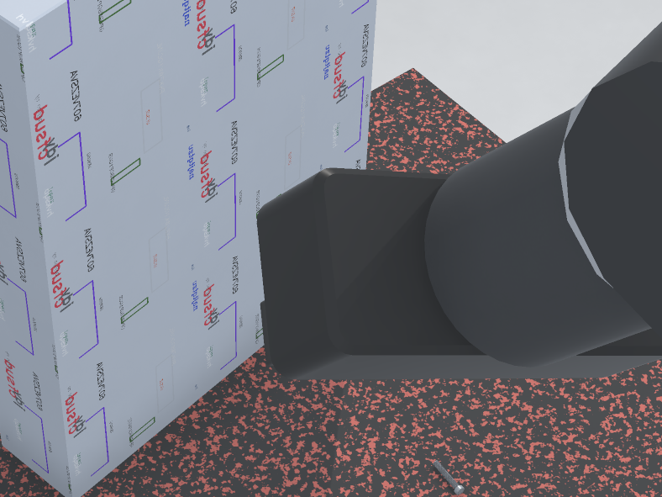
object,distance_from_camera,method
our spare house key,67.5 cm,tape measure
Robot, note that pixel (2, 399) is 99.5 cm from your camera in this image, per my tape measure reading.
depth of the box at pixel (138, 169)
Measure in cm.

89 cm

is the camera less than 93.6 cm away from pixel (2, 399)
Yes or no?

no

